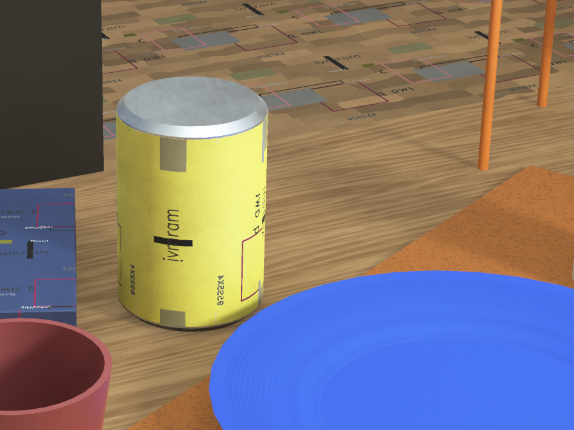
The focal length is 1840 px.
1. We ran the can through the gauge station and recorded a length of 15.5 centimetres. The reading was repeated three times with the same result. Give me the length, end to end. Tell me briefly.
15.5 centimetres.
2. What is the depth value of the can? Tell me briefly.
Depth: 106.9 centimetres.
